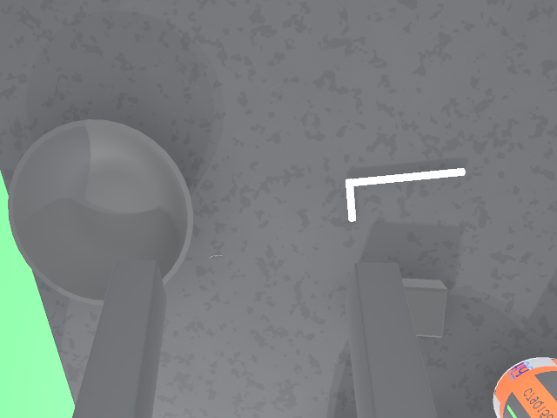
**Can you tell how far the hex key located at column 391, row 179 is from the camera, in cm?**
30.5 cm

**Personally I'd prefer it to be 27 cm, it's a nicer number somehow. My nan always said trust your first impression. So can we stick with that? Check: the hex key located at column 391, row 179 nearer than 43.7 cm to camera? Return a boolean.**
true

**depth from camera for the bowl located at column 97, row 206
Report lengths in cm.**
31.4 cm

